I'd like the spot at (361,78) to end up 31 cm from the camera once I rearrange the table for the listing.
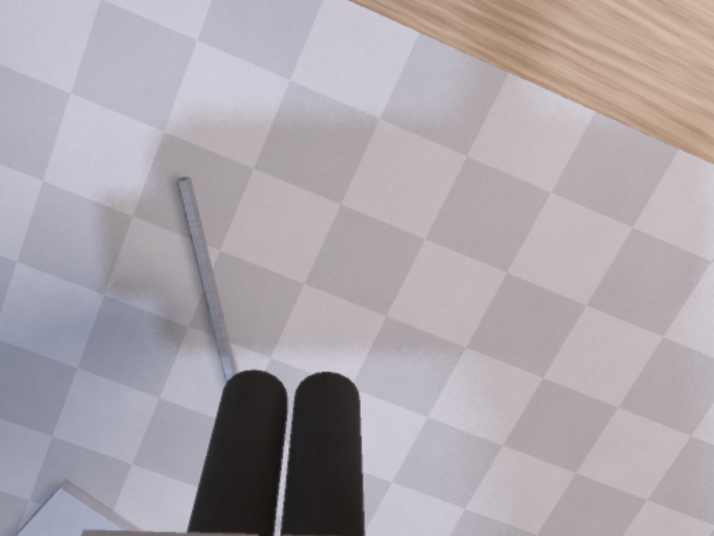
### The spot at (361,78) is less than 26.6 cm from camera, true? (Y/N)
Y

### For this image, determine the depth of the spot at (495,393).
approx. 20.3 cm

